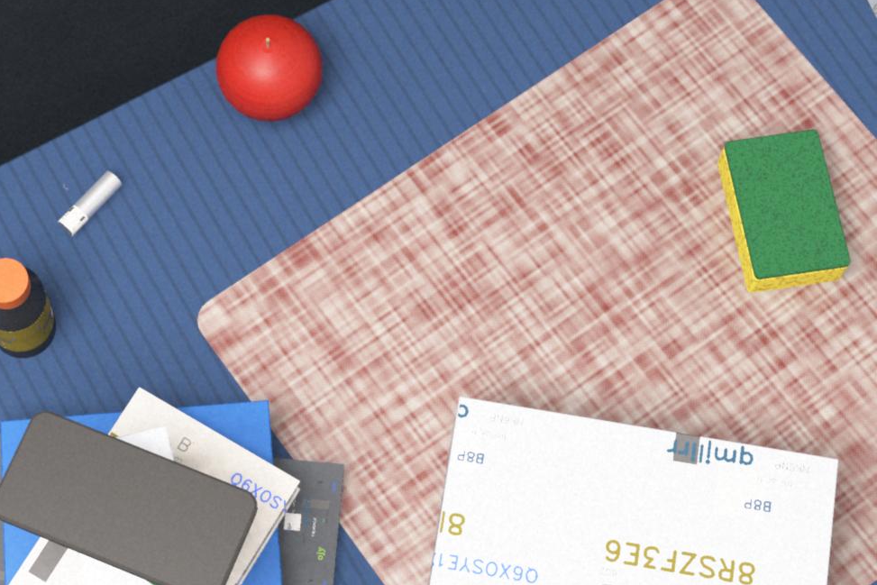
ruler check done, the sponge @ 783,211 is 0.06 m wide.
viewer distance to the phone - 1.04 m
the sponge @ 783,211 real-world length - 0.09 m
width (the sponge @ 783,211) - 0.06 m
